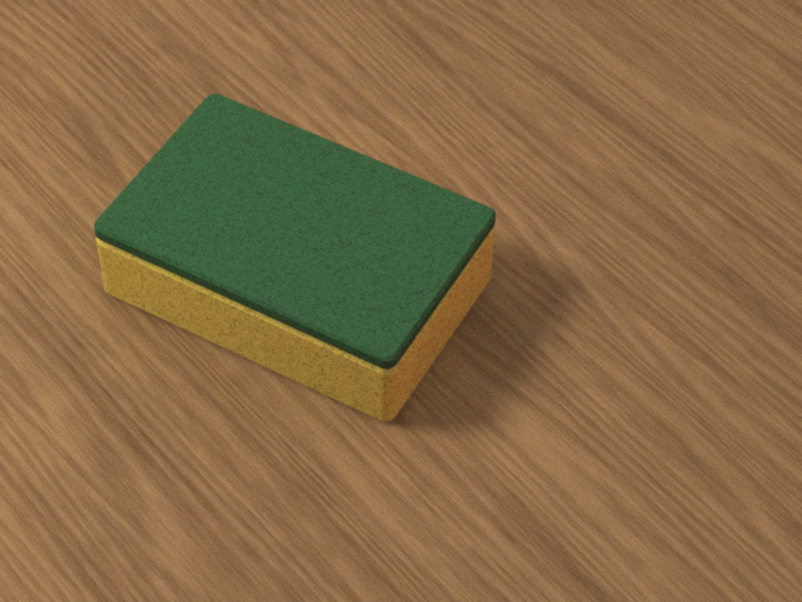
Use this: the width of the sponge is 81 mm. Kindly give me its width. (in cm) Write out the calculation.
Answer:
Physical size = 8.1 cm (from the question)
There's nothing to calculate: the width is 8.1 cm.
